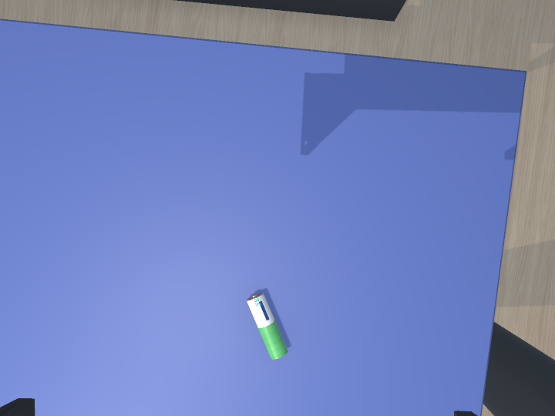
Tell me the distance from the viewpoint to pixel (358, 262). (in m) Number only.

0.33

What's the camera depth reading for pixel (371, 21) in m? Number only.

0.928

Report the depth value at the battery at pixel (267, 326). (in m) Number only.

0.32

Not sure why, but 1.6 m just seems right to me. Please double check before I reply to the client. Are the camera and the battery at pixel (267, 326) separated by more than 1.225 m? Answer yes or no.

no

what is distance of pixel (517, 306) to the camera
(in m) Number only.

0.935

